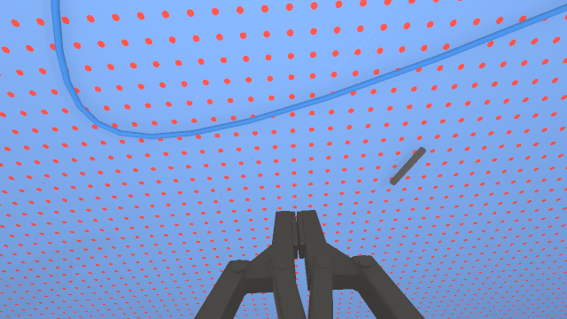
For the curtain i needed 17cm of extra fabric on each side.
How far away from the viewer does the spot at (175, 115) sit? About 16cm from the camera.
